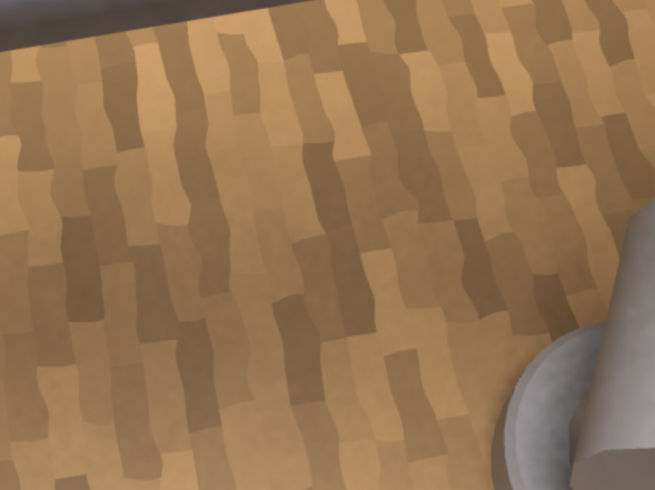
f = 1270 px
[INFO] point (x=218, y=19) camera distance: 26.6 in
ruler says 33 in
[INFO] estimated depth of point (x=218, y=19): 33 in
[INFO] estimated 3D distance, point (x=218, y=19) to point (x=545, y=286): 10.9 in
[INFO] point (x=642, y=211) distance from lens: 23.9 in
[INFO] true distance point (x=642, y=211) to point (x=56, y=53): 15.7 in
